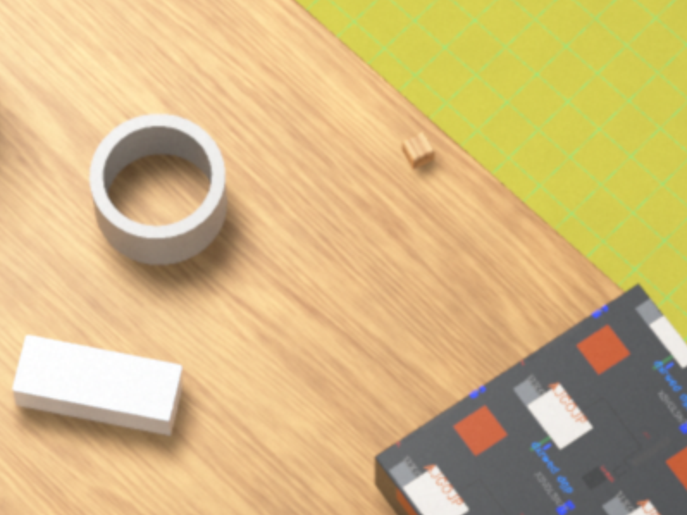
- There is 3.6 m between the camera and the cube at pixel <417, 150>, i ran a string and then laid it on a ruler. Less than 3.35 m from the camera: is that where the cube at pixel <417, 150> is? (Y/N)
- N
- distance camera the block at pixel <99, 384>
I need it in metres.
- 3.51 m
